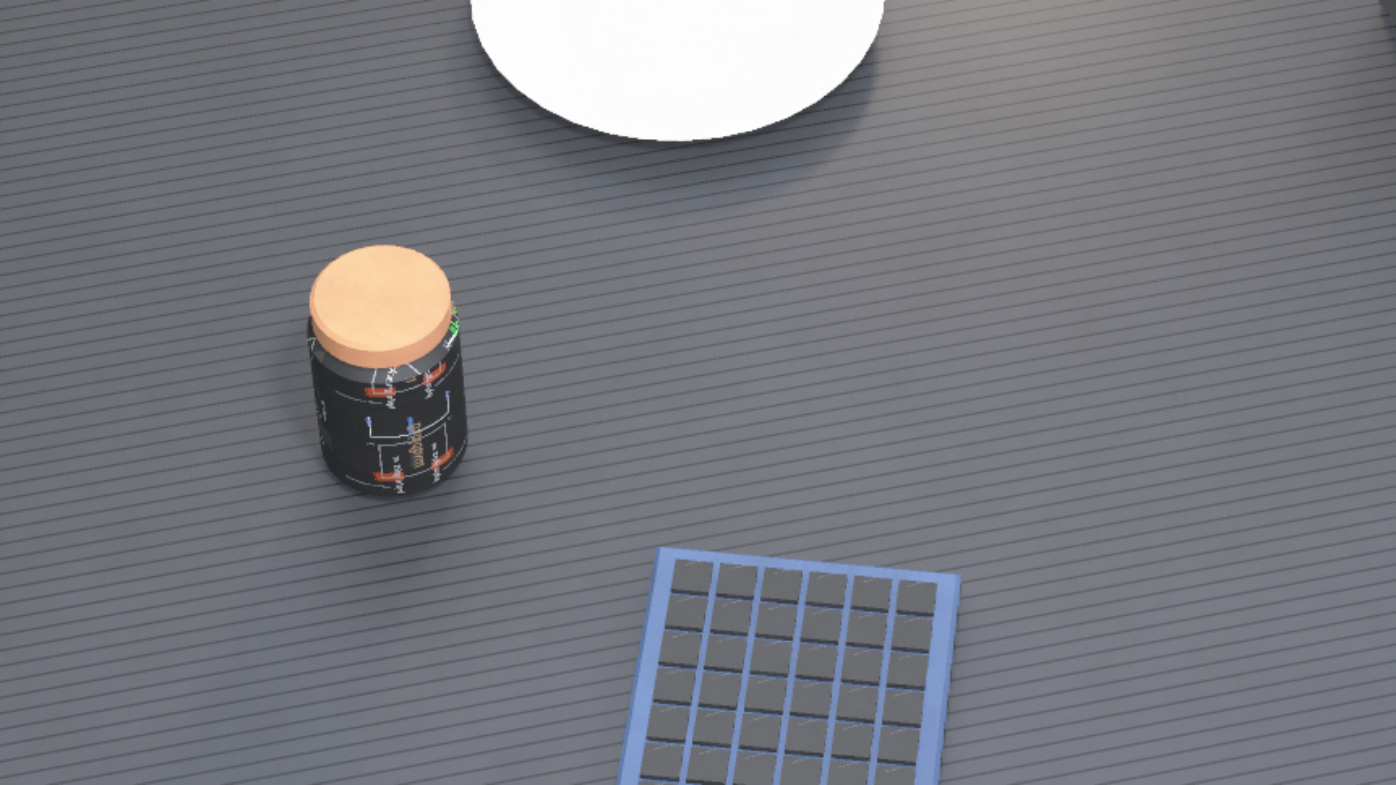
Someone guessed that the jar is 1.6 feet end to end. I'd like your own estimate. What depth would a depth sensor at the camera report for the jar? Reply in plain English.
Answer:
Measured from the camera, the jar is 6 feet away.
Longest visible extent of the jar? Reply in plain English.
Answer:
The overall length of the jar works out to 0.4 feet.
